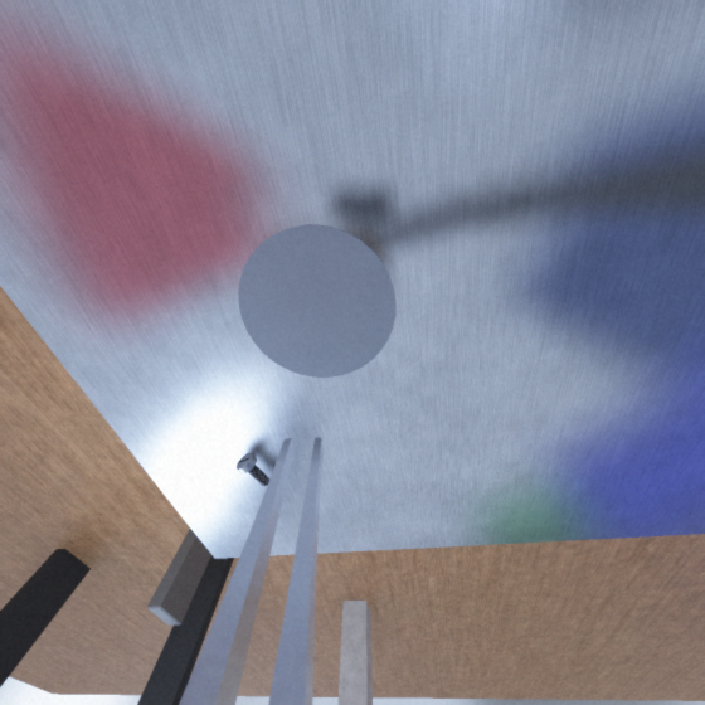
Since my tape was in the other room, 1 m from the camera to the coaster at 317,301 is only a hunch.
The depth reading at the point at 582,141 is 0.117 m.
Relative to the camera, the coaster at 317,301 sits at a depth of 0.151 m.
